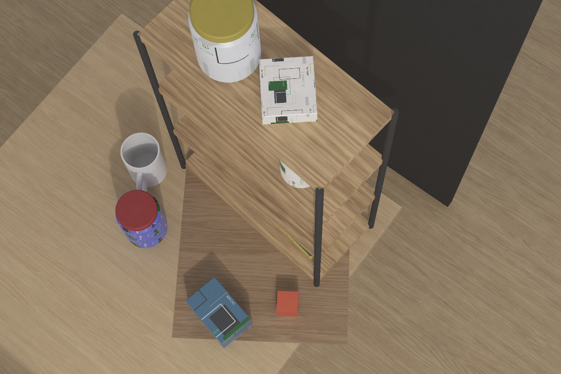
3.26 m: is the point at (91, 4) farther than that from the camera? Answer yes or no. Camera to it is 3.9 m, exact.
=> Yes.
